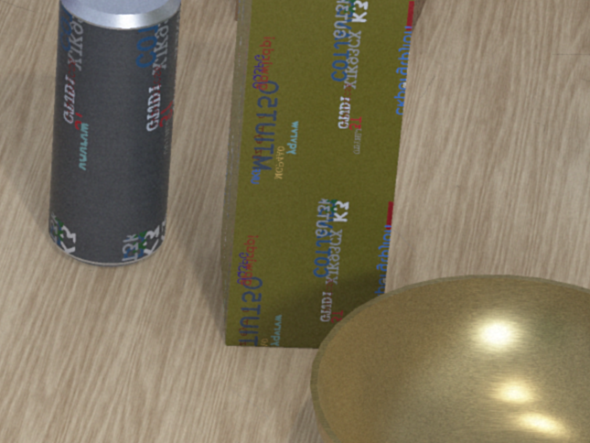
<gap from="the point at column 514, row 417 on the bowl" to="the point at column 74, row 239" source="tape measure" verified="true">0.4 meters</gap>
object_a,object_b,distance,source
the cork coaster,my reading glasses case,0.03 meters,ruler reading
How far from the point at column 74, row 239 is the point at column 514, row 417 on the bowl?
0.4 meters

